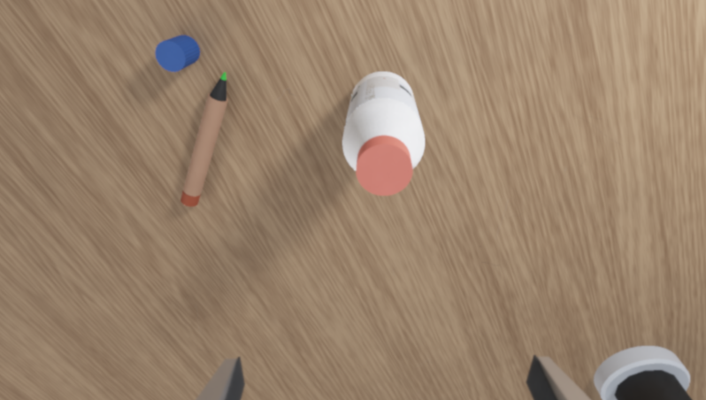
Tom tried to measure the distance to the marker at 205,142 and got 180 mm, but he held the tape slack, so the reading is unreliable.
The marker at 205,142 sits 333 mm from the camera.
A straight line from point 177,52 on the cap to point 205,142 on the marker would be 72 mm long.
